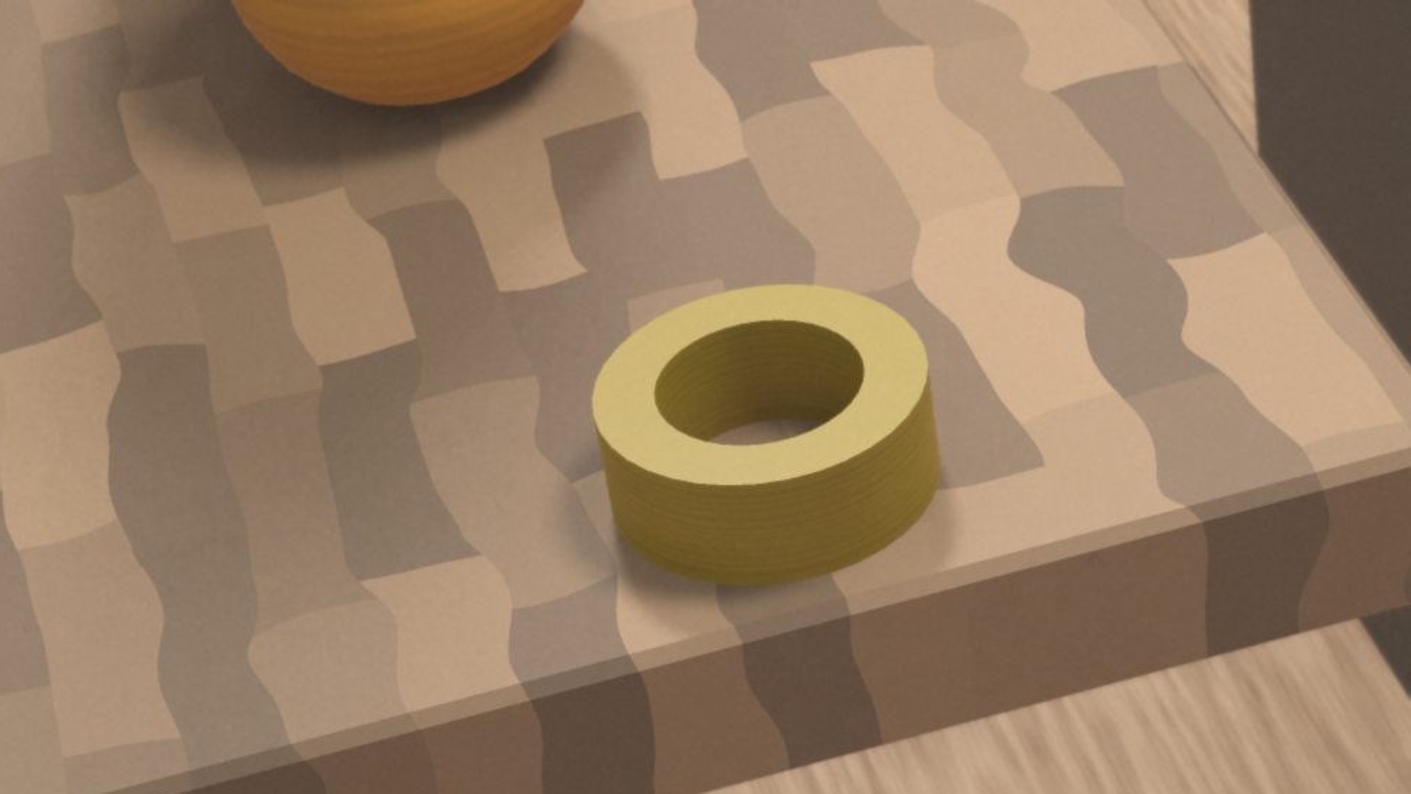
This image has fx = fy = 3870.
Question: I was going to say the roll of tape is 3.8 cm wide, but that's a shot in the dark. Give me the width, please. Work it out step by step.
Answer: Distance from the camera ~ 57.7 cm
Edge pixels: (602, 462), (932, 407)
Apparent size = sqrt((932 - 602)**2 + (462 - 407)**2) = 335 px
True size = distance from the camera * apparent size / focal length = 57.7 * 335 / 3870 = 5.0 cm
